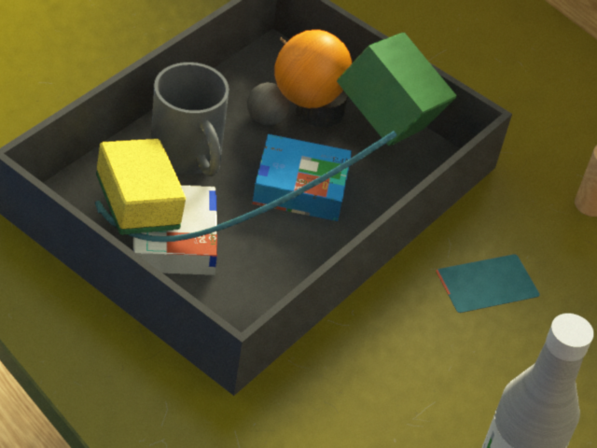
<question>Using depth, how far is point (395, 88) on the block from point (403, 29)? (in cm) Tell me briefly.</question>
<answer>About 25 centimetres.</answer>
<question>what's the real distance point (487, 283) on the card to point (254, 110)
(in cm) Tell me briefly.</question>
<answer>Somewhere around 29 centimetres.</answer>
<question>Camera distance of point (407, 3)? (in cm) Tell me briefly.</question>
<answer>About 164 centimetres.</answer>
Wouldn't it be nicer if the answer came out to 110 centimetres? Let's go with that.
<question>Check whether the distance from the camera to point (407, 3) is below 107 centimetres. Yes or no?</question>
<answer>no</answer>
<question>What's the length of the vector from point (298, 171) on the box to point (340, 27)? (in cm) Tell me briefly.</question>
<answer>20 centimetres</answer>
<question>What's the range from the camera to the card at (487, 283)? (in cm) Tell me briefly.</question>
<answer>About 137 centimetres.</answer>
